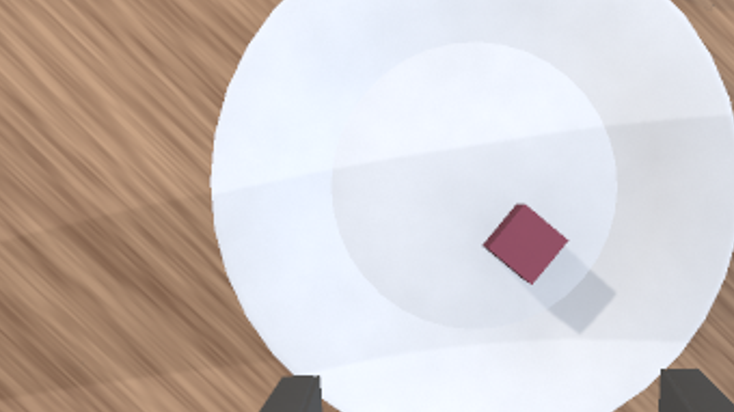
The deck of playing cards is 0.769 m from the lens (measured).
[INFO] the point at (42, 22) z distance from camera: 0.35 m.
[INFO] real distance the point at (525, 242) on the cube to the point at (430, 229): 0.045 m.
